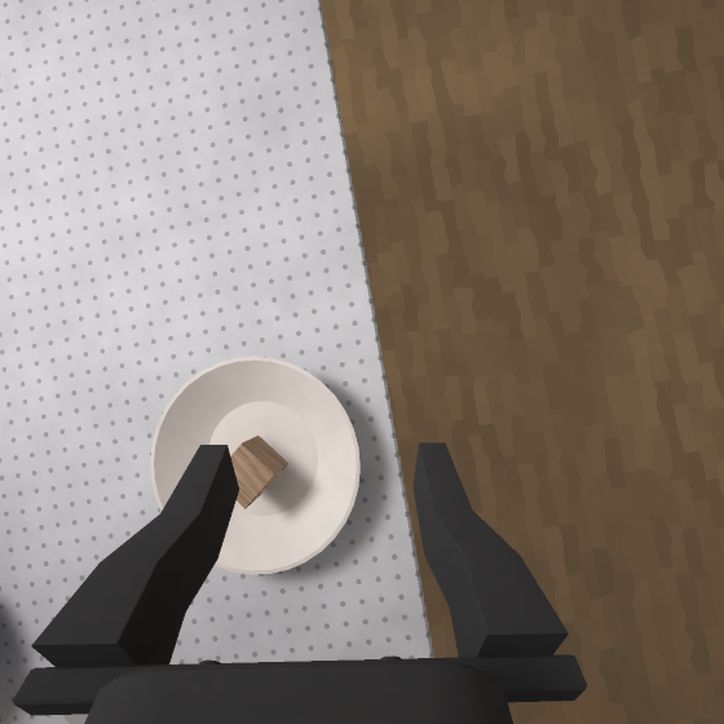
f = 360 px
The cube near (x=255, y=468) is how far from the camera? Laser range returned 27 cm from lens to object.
27 cm
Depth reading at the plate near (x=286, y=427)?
30.4 cm
